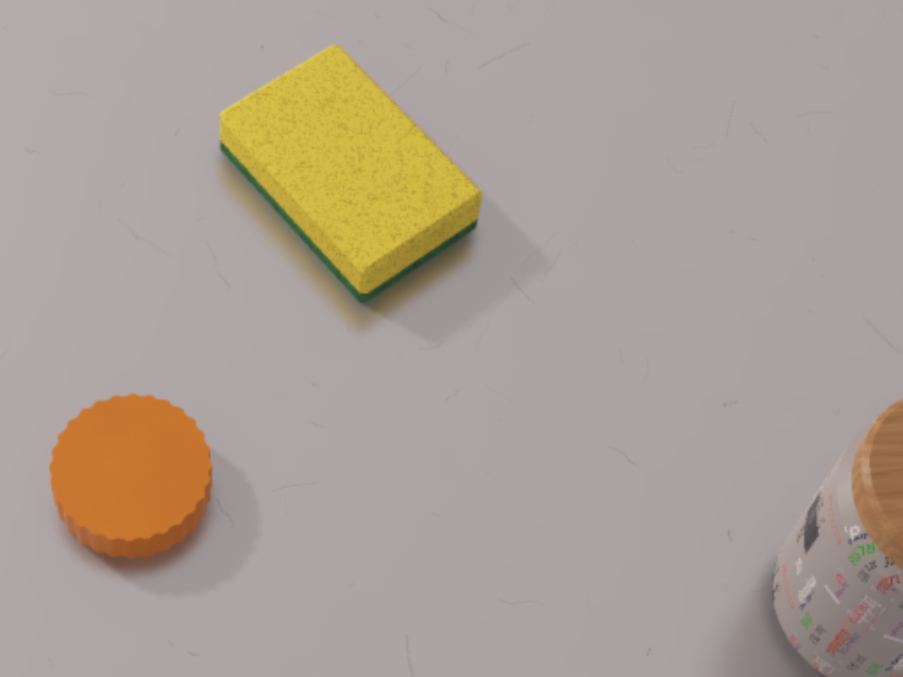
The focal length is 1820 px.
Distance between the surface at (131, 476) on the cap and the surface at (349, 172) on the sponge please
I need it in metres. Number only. 0.148
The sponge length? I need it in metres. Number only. 0.095
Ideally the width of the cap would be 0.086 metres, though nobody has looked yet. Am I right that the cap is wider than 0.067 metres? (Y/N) N.
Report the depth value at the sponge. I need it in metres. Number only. 0.707
